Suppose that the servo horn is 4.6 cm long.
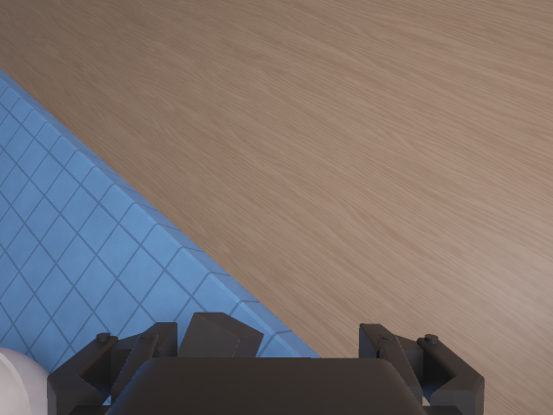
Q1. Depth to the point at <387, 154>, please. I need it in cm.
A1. 88.1

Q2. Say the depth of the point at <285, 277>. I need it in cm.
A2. 89.9

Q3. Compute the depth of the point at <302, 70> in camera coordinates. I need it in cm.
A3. 103.3

